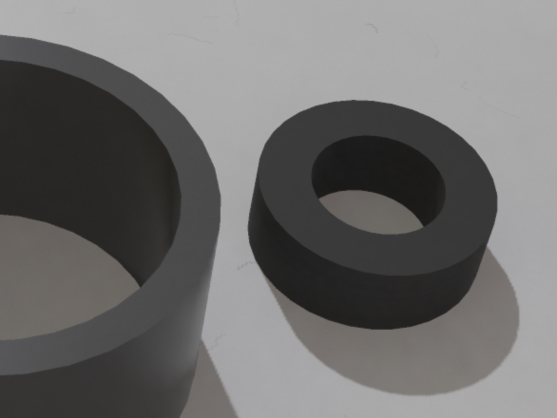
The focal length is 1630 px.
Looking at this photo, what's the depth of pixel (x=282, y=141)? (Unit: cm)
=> 38.3
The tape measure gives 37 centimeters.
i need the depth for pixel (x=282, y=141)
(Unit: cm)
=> 37
